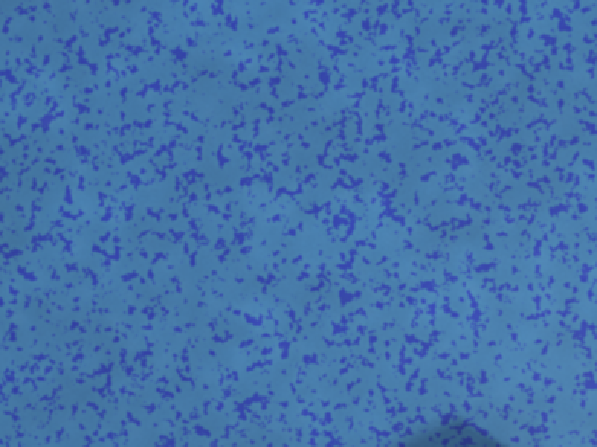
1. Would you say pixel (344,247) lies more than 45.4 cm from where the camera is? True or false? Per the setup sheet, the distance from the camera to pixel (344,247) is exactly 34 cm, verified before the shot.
false
